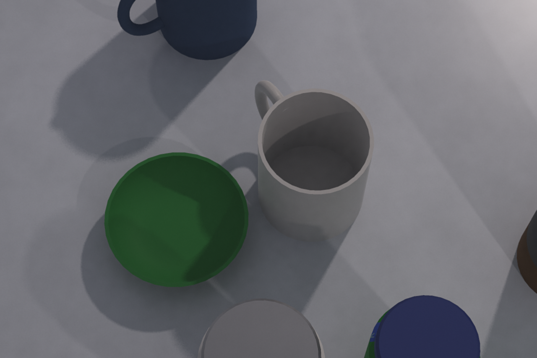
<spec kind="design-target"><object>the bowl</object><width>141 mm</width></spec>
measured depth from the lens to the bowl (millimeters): 986
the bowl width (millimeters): 113
